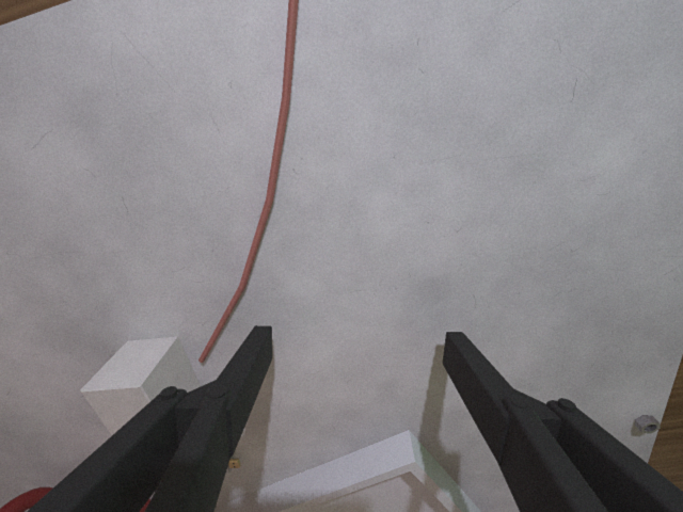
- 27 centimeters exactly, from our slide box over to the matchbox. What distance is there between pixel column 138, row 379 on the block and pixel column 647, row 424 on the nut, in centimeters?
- Roughly 27.7 cm.
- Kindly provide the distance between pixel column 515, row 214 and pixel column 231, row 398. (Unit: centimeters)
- Roughly 13 cm in a straight line.
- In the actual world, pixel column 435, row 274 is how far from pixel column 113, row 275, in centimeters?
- About 15.3 cm.
